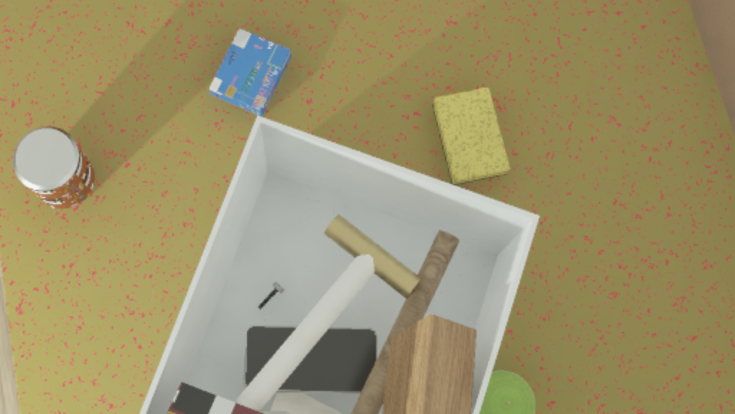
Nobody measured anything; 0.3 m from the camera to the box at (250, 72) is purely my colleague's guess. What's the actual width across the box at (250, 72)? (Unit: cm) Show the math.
Distance ≈ 138.7 cm
Edges: (224, 59), (276, 84)
Size in pixels = √((276 − 224)² + (84 − 59)²) = 58 px
Focal length ≈ 1140 px
True size = distance × size in pixels / focal length = 138.7 × 58 / 1140 = 7.1 cm
